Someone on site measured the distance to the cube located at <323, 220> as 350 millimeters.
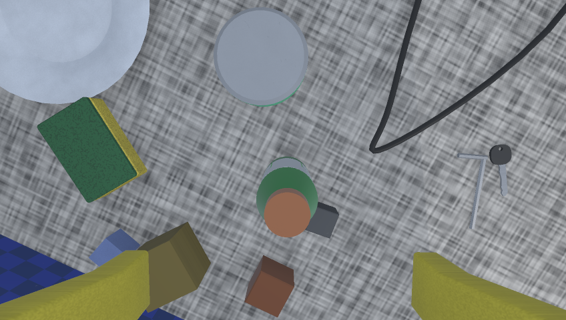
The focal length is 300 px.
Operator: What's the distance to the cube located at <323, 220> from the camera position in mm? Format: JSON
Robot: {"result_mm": 350}
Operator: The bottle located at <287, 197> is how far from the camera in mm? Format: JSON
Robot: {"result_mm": 229}
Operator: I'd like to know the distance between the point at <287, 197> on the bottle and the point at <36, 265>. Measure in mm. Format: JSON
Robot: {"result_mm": 954}
